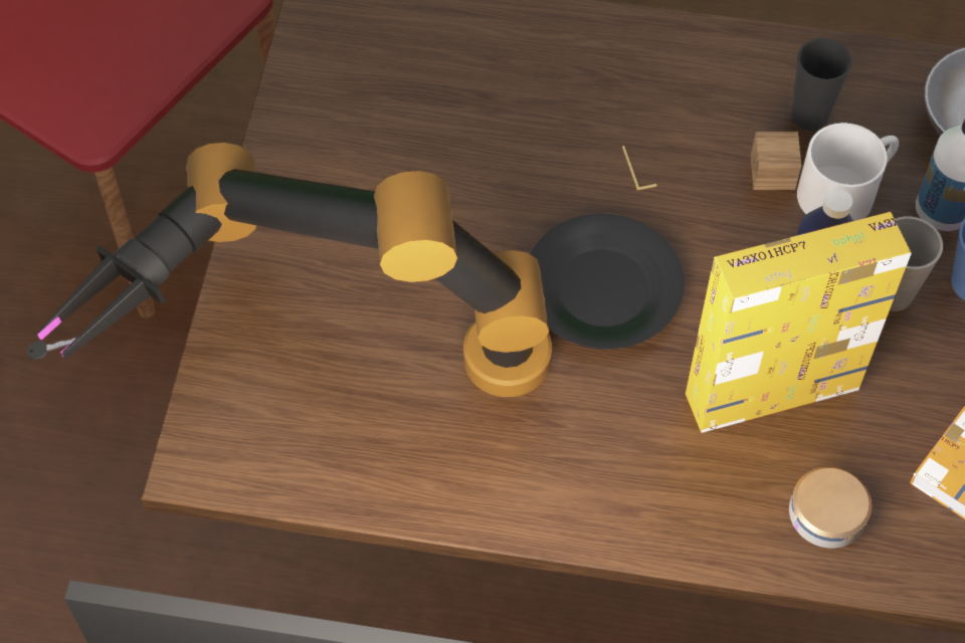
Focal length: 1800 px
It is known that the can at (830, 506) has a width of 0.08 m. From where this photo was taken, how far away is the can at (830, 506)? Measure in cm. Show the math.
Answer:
Actual size ≈ 8.0 cm, as given
Edges: (792, 494), (867, 519)
Size in the image = √((867 - 792)² + (519 - 494)²) = 79 px
Depth = focal length · actual size / size in the image = 1800 · 8.0 / 79 = 182.3 cm
